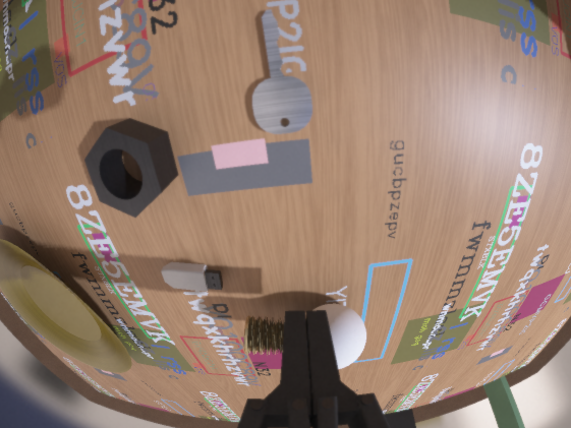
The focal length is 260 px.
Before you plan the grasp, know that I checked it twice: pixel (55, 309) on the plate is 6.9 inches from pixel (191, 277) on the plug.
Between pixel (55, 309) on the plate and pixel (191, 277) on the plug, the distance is 6.9 inches.
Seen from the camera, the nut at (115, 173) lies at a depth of 3.5 inches.
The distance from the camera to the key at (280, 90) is 3.1 inches.
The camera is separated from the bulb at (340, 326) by 4.3 inches.
